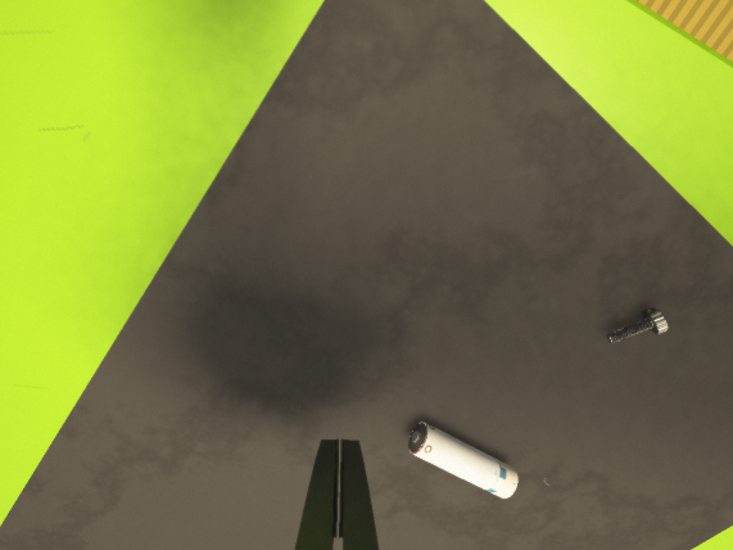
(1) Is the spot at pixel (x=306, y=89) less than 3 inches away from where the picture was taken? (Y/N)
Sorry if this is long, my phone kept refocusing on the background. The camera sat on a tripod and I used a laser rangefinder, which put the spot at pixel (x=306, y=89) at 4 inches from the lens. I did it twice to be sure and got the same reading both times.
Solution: N.
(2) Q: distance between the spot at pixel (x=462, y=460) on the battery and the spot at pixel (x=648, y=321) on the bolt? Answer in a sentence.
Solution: The straight-line distance between the spot at pixel (x=462, y=460) on the battery and the spot at pixel (x=648, y=321) on the bolt is 3 inches.
